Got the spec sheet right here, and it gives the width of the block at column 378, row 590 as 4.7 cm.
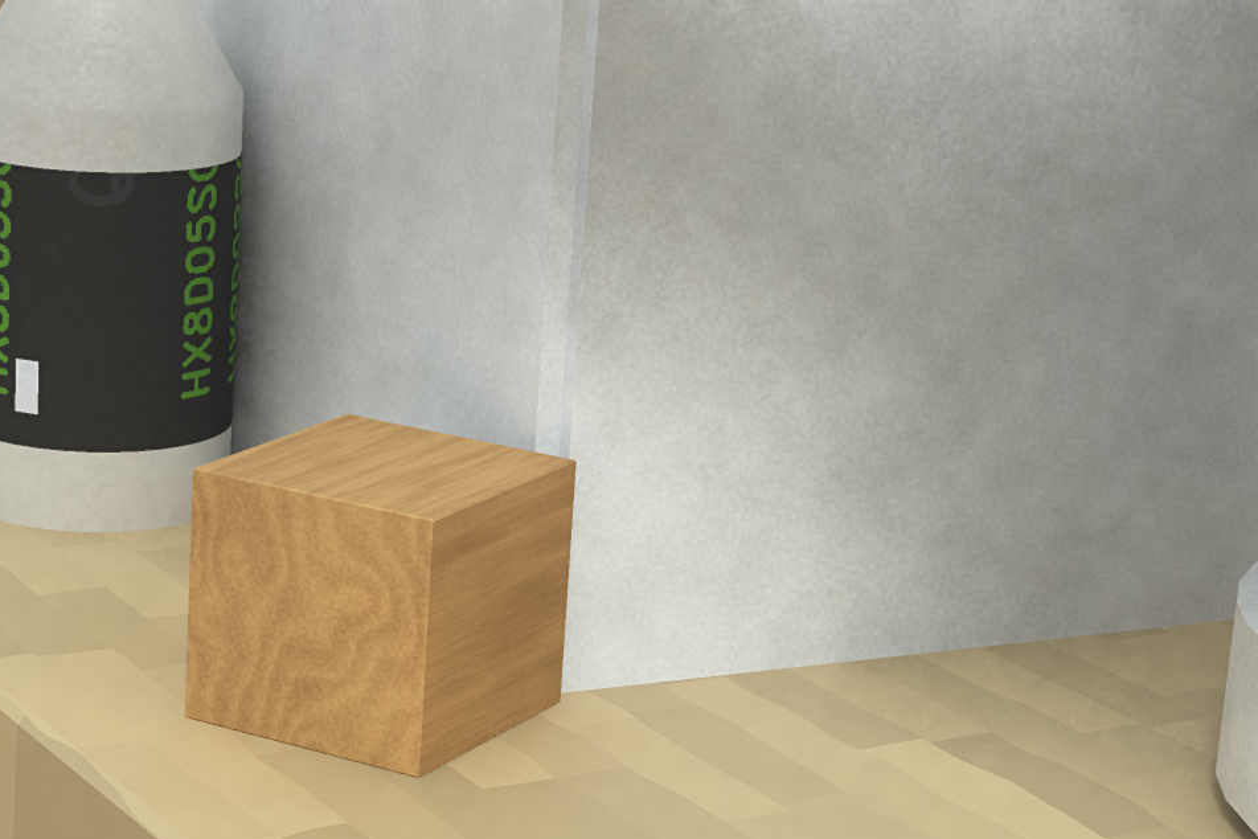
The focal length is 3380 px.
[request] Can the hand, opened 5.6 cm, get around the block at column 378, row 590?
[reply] yes
